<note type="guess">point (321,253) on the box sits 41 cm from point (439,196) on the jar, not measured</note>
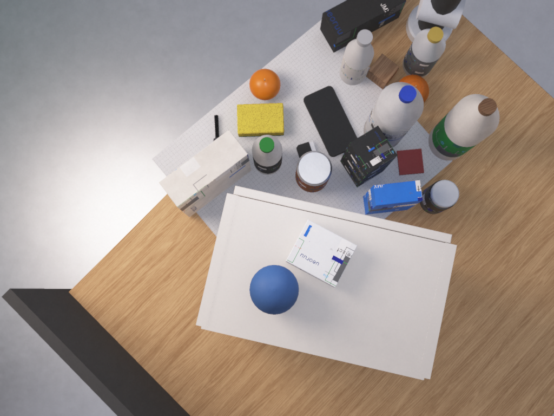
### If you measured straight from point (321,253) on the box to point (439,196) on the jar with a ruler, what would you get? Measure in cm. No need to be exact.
49

